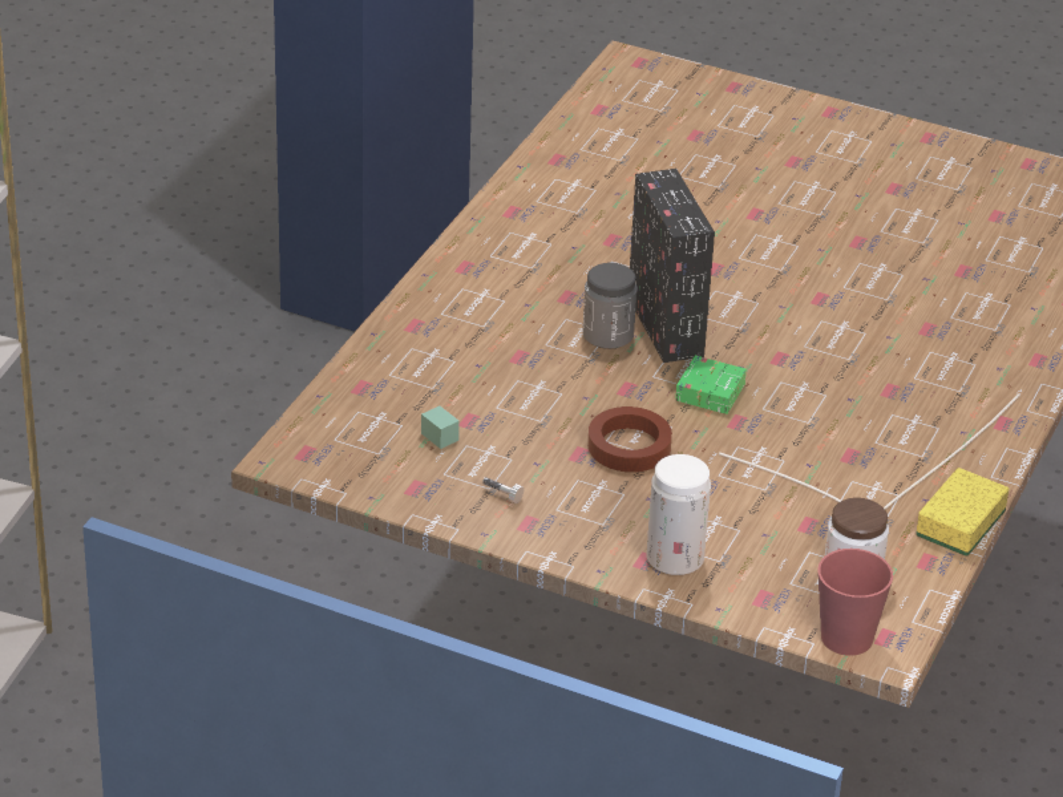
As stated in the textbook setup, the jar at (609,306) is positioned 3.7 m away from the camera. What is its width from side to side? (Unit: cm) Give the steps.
Depth ≈ 370.0 cm, as given
Edges: (583, 304), (635, 307)
Apparent size = sqrt((635 - 583)^2 + (307 - 304)^2) = 52 px
Focal length ≈ 2970 px
True size = depth * apparent size / focal length = 370.0 * 52 / 2970 = 6.5 cm
